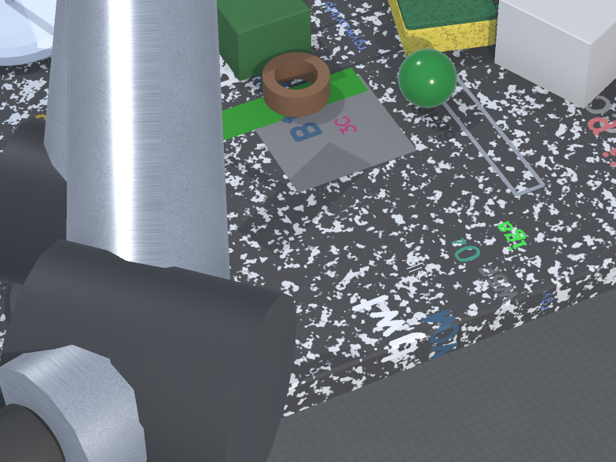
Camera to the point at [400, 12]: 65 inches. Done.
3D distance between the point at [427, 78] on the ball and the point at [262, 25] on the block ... 5 inches.
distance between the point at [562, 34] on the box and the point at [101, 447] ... 27 inches.
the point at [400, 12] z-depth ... 65 inches.
